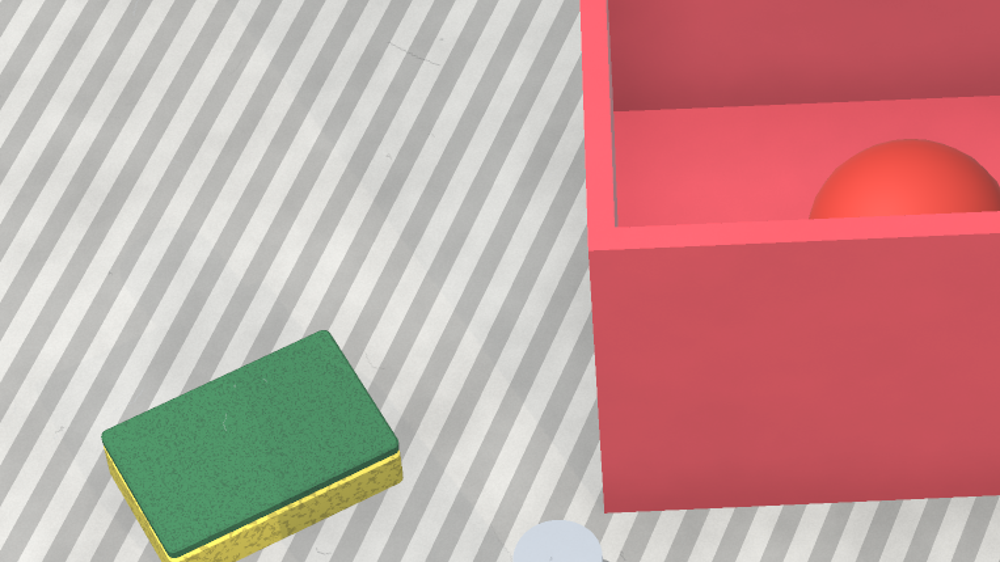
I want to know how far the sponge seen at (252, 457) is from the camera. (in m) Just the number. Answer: 1.5
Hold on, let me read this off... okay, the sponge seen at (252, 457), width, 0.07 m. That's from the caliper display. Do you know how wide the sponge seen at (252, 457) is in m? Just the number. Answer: 0.07
